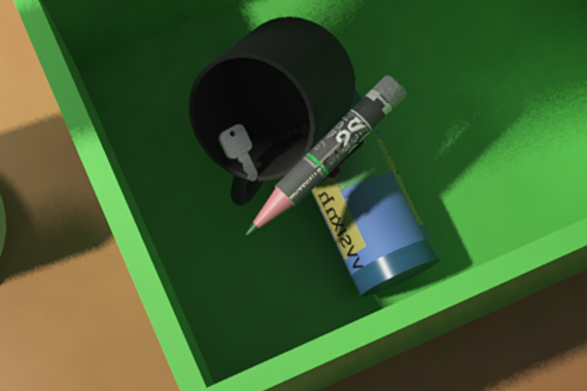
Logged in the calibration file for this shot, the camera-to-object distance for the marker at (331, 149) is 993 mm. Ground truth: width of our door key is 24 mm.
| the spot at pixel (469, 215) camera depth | 1159 mm |
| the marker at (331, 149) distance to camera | 993 mm |
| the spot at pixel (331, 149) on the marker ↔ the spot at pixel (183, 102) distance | 230 mm |
